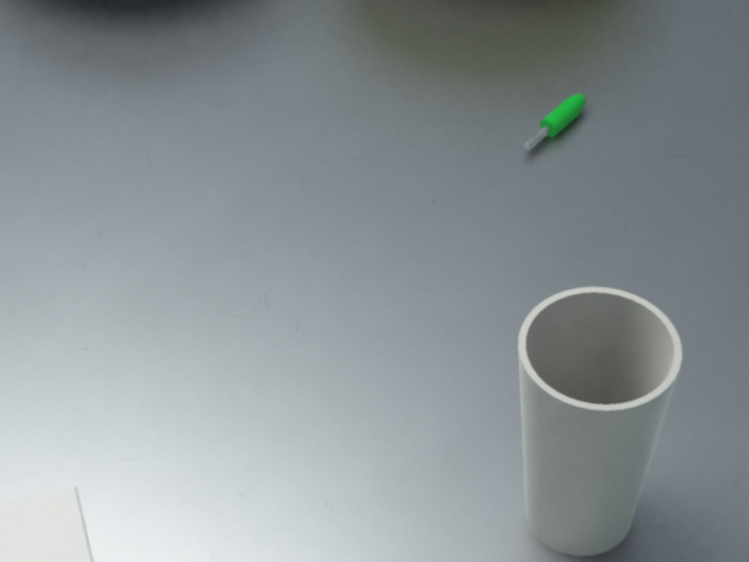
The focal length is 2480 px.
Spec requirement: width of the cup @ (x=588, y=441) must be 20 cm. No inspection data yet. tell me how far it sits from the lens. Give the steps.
Actual span ≈ 5.8 cm
Opposite edges: (522, 421), (662, 421)
Span in pixels = 662 - 522 = 140 px
Depth = focal length * actual span / span in pixels = 2480 * 5.8 / 140 = 102.7 cm
